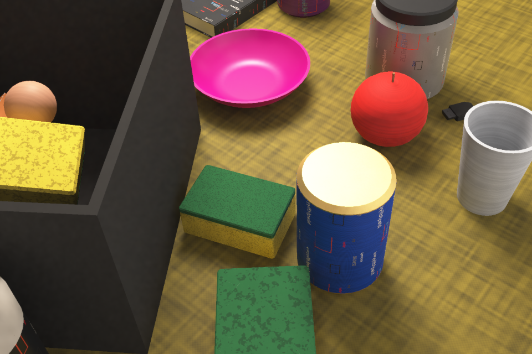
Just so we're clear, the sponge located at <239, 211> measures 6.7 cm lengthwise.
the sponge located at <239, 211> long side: 6.7 cm
